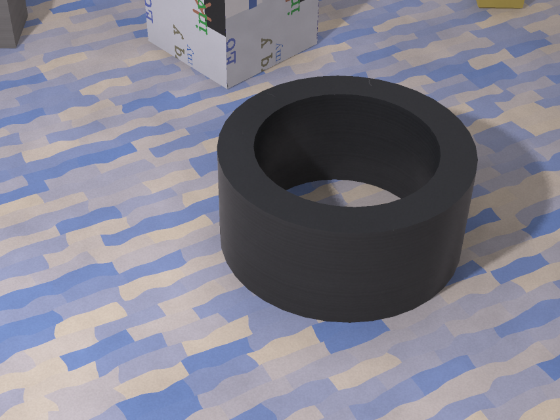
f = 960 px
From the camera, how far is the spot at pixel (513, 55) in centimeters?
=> 53.6 centimeters
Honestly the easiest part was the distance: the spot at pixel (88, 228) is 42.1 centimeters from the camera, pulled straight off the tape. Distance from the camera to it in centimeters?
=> 42.1 centimeters
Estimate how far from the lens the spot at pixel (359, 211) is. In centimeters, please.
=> 35.9 centimeters
